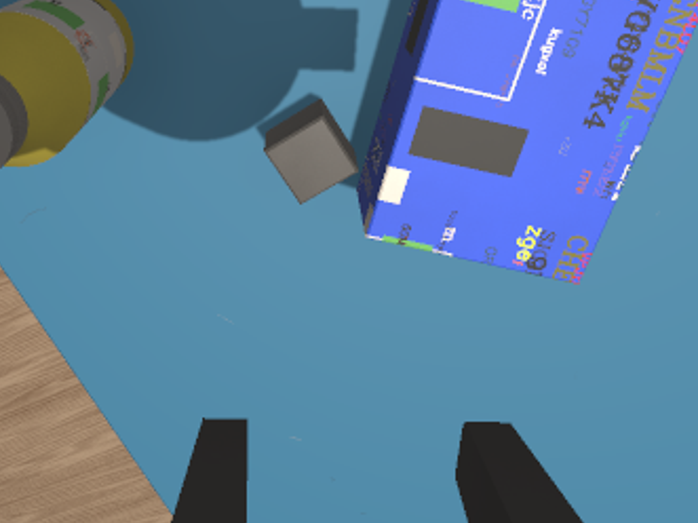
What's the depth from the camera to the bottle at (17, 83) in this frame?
7.9 inches.
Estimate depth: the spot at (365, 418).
15.4 inches.
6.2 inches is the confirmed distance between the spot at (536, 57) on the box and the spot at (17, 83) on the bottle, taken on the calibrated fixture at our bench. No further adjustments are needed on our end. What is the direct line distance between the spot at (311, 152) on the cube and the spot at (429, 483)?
7.7 inches.
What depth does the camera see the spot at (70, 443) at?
53.2 inches.
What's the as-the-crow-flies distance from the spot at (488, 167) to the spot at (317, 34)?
3.2 inches.
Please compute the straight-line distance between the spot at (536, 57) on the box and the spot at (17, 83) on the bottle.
6.2 inches.
